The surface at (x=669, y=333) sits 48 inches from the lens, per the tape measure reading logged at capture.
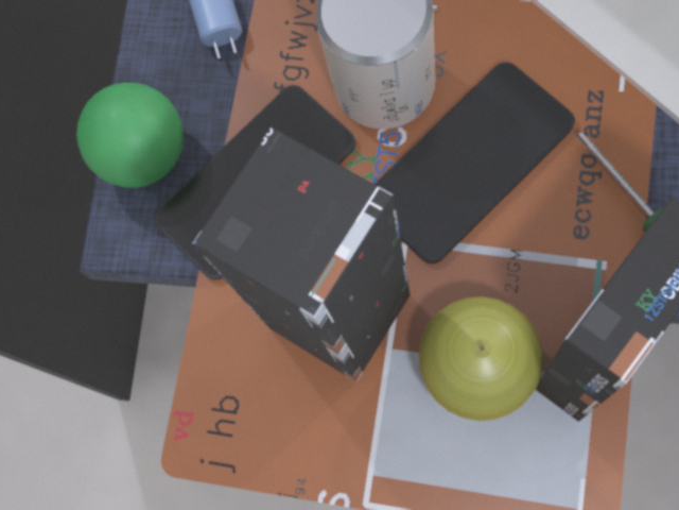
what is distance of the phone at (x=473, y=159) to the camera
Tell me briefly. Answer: 21.8 inches.
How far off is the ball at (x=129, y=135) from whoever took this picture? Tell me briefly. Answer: The depth is 20.8 inches.
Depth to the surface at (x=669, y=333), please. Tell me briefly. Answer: That's 48 inches.
